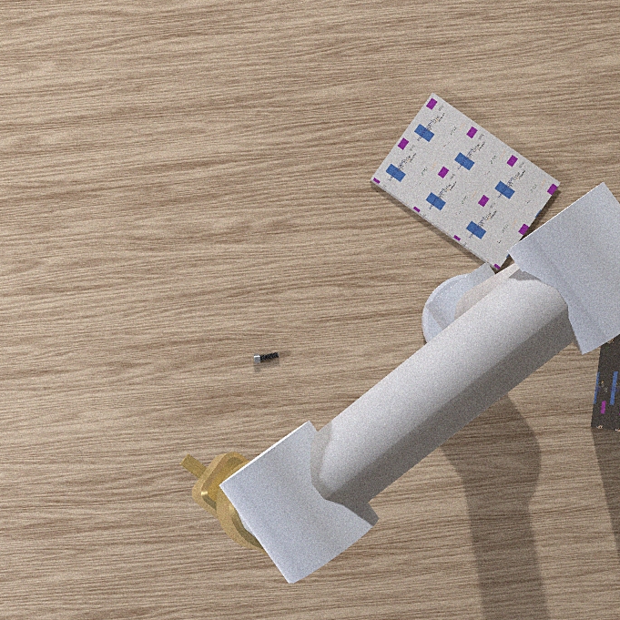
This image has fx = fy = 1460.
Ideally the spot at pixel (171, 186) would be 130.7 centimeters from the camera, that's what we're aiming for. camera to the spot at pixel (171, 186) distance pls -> 165.4 centimeters
